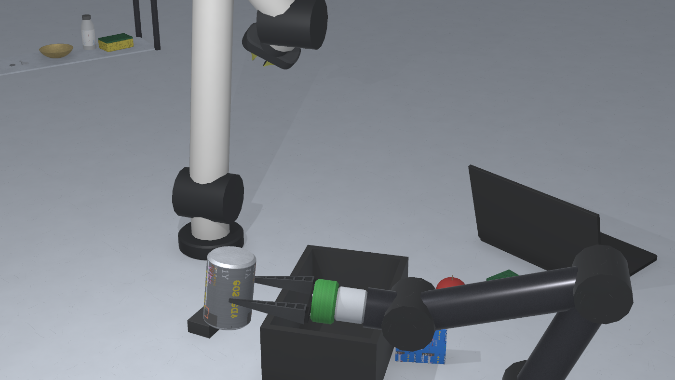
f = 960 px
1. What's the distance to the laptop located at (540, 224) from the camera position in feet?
6.4 feet
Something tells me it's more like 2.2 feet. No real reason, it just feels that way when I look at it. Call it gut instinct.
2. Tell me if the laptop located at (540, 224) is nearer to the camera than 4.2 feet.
No
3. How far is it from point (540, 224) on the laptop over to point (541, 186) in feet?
1.5 feet
